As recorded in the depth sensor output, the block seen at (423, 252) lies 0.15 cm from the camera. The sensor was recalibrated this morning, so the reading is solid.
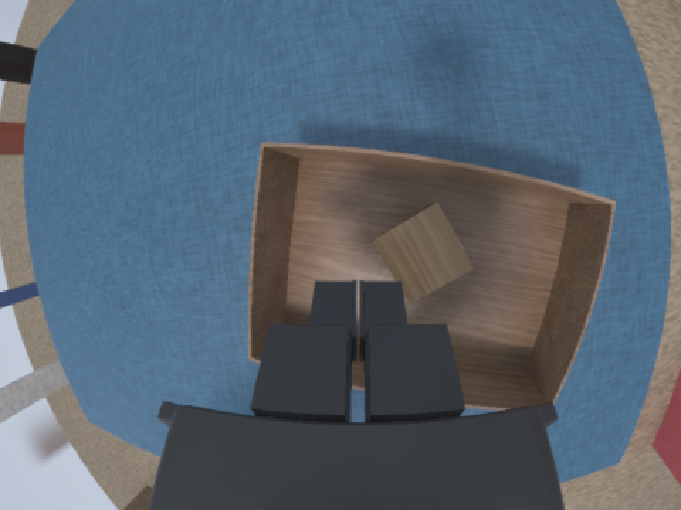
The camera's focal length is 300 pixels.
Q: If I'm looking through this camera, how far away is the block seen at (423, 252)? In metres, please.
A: About 0.15 m, going by the photo. Is 0.15 cm a typo?
